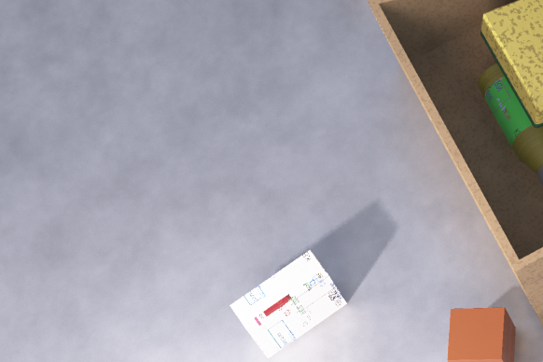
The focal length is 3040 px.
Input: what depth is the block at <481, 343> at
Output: The depth is 259 cm.
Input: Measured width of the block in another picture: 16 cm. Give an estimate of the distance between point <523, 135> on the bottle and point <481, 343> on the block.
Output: It comes to 20 cm.
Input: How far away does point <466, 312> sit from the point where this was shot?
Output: Roughly 260 cm.
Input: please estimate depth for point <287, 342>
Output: 269 cm.
